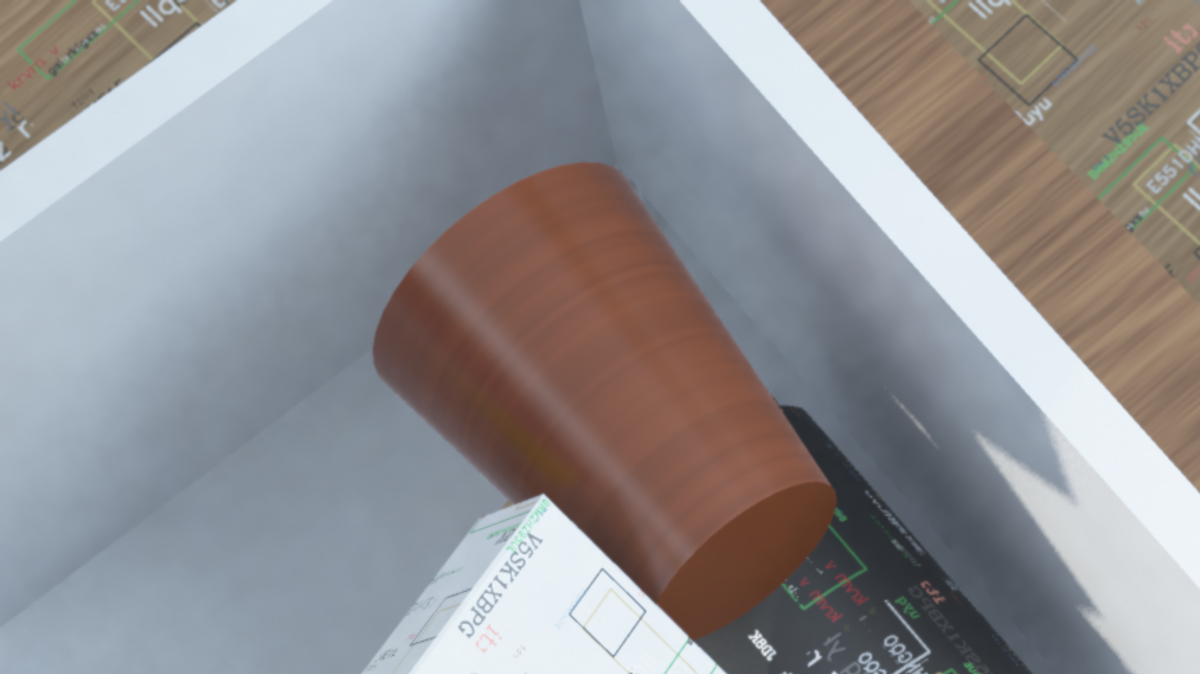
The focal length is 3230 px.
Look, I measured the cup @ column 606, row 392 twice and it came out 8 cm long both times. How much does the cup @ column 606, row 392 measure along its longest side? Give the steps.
Physical span ~ 8.0 cm (your figure)
So the length is 8.0 cm.
